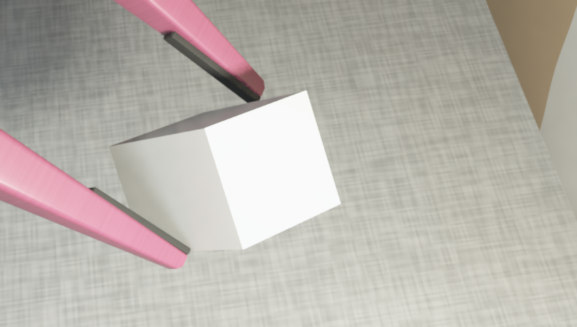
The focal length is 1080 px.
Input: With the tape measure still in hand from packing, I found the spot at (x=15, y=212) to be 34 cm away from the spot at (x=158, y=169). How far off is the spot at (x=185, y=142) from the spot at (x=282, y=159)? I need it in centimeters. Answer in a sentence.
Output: It comes to 3.4 cm.
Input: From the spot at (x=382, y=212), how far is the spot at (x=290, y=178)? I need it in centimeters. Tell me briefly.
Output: 33.3 cm
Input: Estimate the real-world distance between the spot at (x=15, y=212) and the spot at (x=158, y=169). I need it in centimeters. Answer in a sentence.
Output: I get 34 cm.
